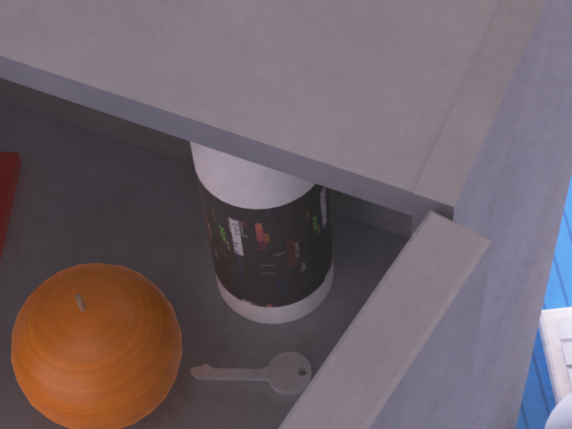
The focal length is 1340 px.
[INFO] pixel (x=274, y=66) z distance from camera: 0.287 m
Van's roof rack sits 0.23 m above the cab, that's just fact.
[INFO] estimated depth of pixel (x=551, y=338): 0.889 m
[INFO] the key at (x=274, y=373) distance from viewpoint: 0.566 m
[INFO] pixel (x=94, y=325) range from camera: 0.516 m
